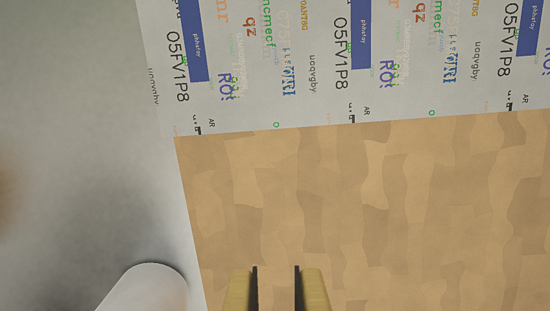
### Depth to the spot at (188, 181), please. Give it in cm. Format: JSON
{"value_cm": 33.3}

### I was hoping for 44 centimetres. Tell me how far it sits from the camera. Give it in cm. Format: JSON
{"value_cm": 33.3}

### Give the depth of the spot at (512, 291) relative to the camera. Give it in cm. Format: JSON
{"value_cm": 37.4}

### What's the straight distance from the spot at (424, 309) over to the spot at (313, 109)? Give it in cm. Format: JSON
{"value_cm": 22}

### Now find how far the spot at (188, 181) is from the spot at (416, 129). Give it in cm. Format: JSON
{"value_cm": 18.5}

